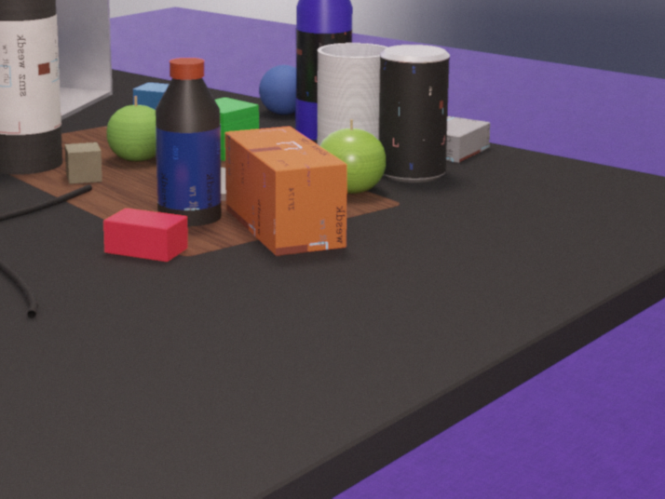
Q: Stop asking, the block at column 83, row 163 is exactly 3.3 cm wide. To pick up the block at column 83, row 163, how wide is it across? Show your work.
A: Physical size = 3.3 cm, as given
There's nothing to calculate: the width is 3.3 cm.
